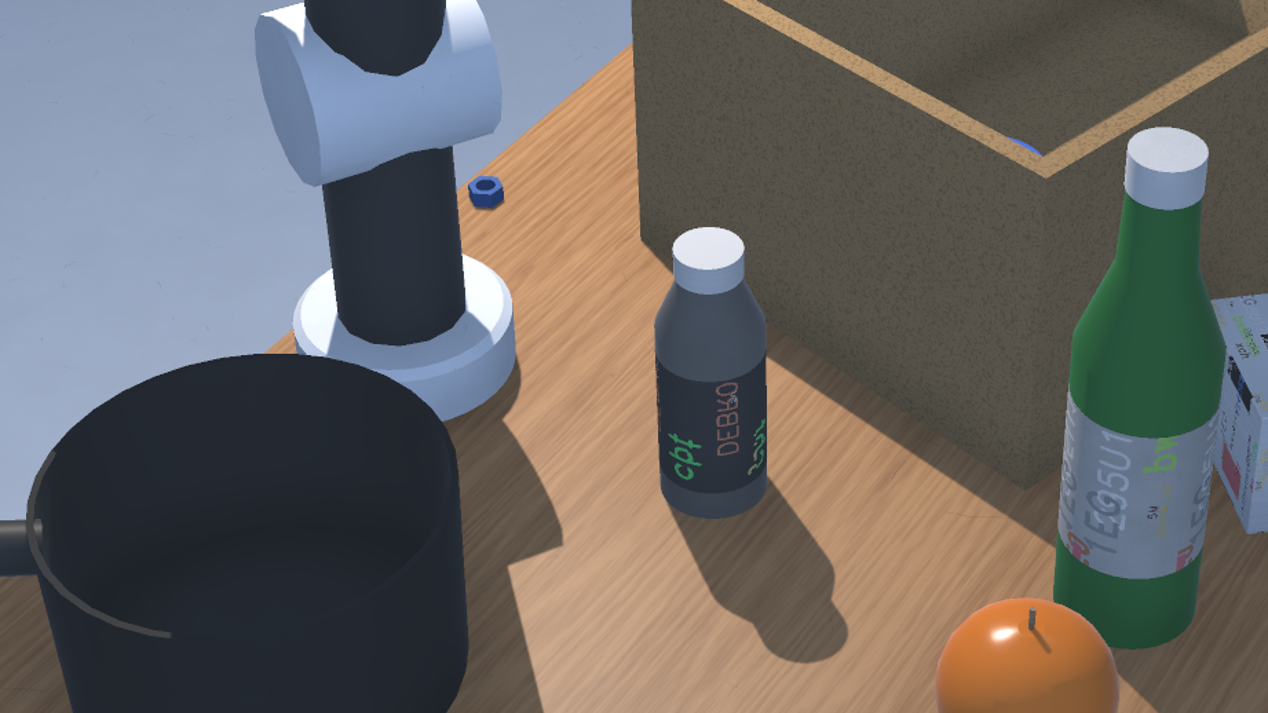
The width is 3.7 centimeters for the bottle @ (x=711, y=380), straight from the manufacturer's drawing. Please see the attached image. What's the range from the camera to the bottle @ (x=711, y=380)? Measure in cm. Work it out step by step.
Actual size = 3.7 cm (as stated)
Edge pixels: (655, 374), (765, 371)
Size in pixels = √((765 - 655)² + (374 - 371)²) = 110 px
Focal length ≈ 2690 px
Depth = focal length · actual size / size in pixels = 2690 · 3.7 / 110 = 90.5 cm
